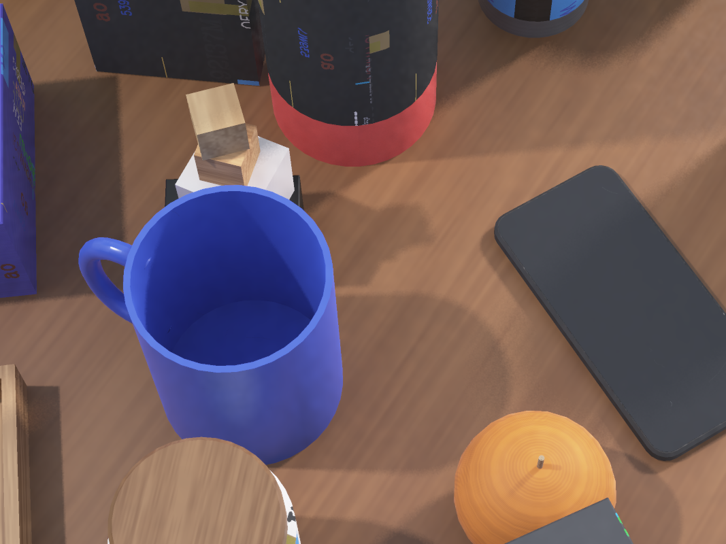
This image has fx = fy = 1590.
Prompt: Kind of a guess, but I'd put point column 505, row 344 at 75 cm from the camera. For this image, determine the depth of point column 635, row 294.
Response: It's roughly 78.5 cm from the lens.

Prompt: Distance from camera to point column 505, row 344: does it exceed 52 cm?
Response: Yes.

